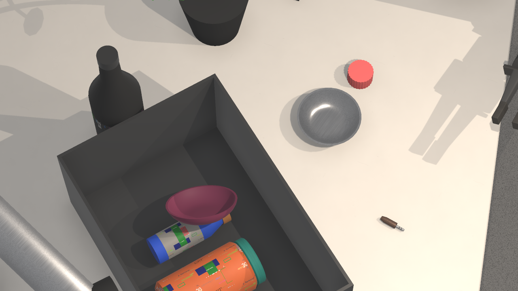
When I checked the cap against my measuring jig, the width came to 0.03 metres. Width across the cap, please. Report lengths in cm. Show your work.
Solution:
Actual span ≈ 3.0 cm, as given
So the width is 3.0 cm.
